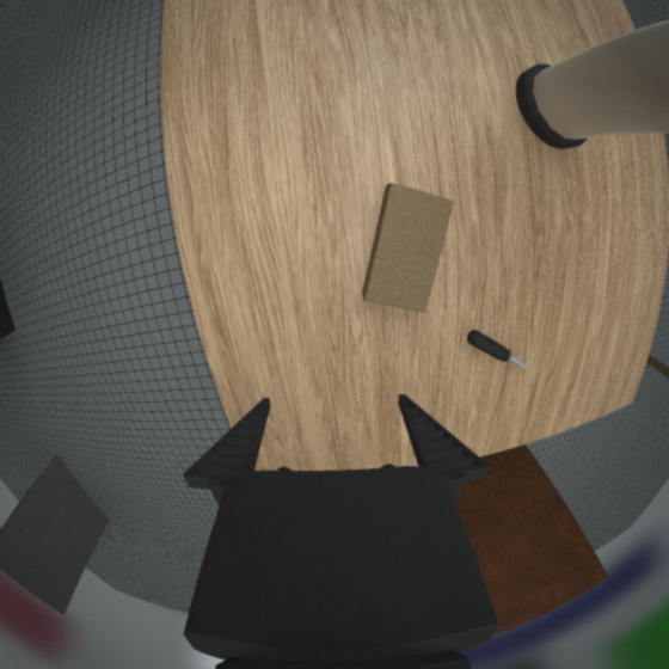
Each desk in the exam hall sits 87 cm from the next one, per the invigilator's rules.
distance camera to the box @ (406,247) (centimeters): 21
